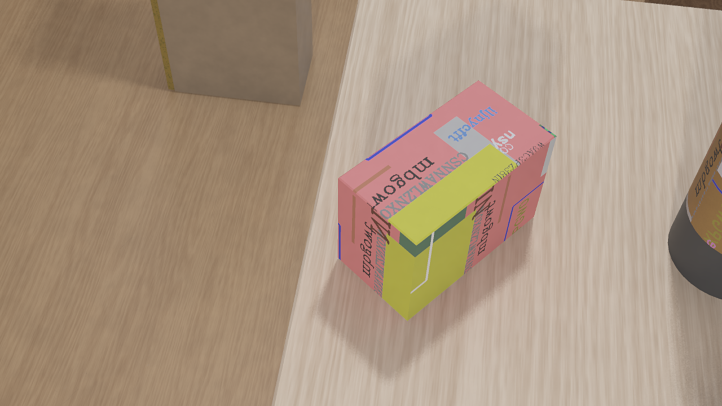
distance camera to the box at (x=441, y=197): 0.51 m.
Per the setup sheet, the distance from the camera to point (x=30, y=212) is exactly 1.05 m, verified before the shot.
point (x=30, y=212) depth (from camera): 1.05 m.
